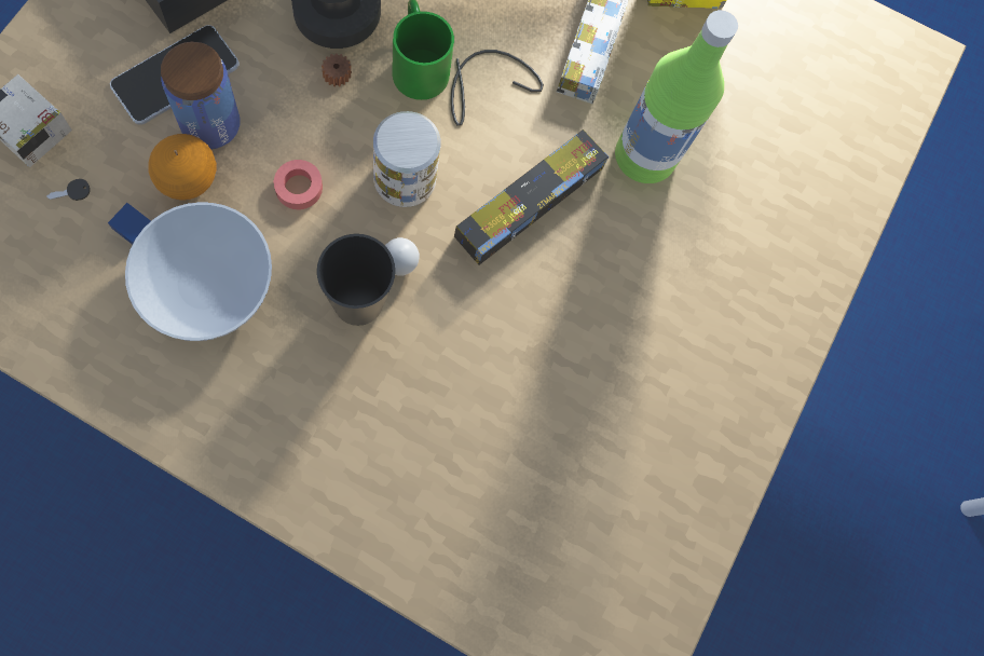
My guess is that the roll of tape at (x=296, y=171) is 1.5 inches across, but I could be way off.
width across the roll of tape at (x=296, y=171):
2.2 inches.
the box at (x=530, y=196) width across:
2 inches.
